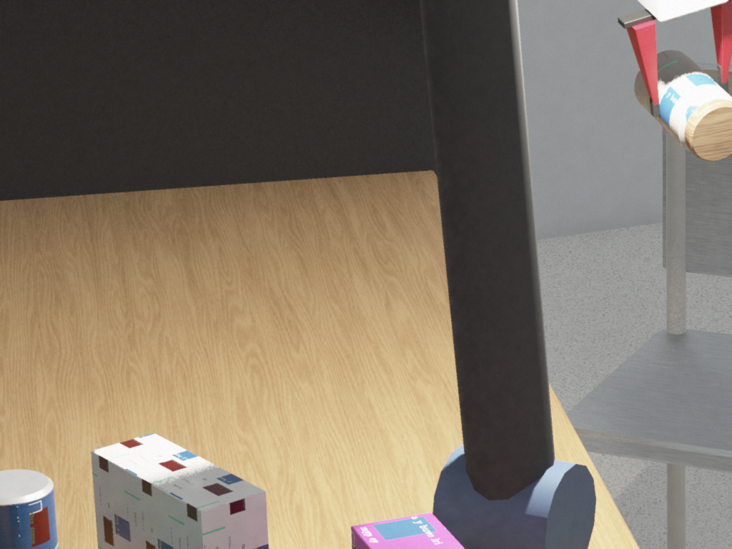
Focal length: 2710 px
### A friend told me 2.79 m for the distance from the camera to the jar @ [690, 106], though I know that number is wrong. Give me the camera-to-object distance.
2.5 m

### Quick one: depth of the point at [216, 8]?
3.57 m

